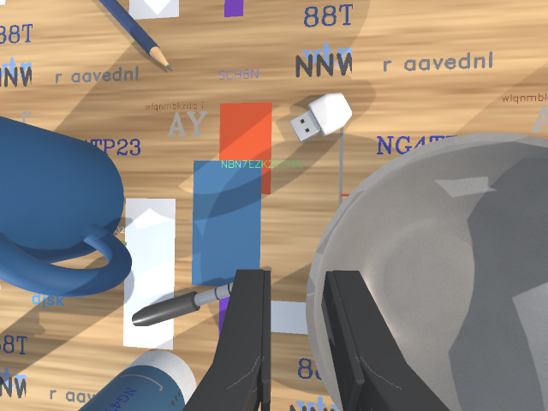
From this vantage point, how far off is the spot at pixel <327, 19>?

148 millimeters.

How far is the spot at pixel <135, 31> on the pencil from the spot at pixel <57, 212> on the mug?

106 millimeters.

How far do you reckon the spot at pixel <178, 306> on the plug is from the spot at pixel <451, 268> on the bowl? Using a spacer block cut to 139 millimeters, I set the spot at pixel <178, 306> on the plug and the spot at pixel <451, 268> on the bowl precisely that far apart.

139 millimeters.

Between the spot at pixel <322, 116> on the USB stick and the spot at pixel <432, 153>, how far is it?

55 millimeters.

